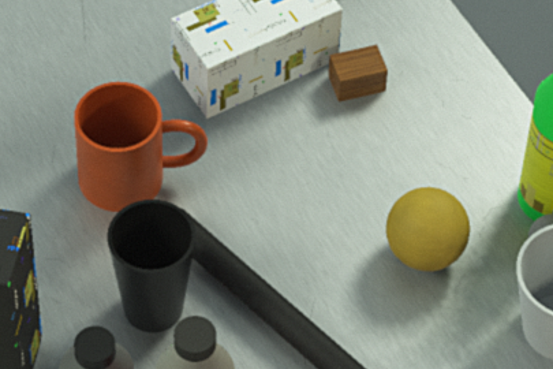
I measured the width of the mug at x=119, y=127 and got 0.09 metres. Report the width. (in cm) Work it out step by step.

Physical size = 9.0 cm (as stated)
No estimate is needed, so the answer is 9.0 cm.
